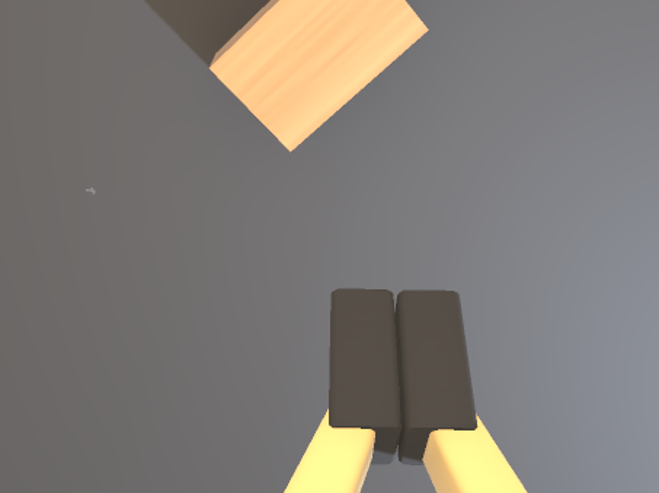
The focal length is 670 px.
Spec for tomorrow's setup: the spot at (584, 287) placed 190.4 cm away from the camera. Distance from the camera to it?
24.4 cm or so.
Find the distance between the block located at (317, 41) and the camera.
Roughly 17.8 cm from the viewpoint.
